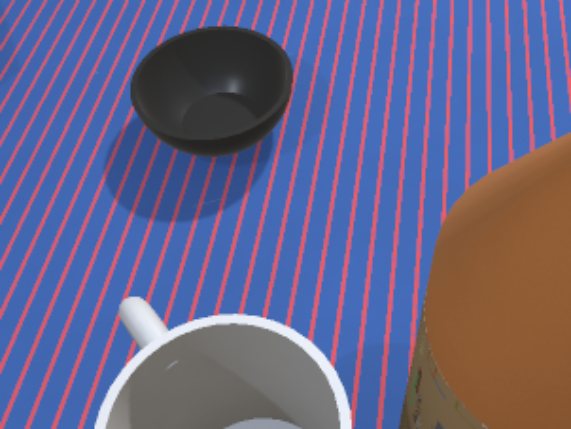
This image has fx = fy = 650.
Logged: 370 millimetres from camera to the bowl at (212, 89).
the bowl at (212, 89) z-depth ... 370 millimetres.
